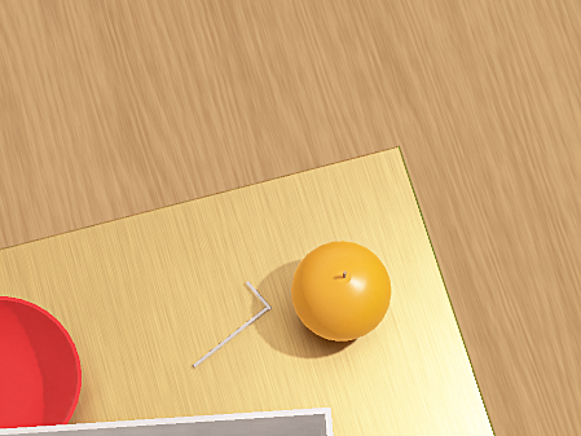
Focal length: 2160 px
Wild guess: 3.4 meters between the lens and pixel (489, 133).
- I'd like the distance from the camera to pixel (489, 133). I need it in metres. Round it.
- 2.7 meters.
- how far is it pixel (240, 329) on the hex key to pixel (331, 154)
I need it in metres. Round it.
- 1.1 meters.
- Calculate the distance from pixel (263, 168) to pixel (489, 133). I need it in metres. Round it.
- 0.3 meters.
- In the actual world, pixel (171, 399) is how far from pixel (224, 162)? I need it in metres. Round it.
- 1.1 meters.
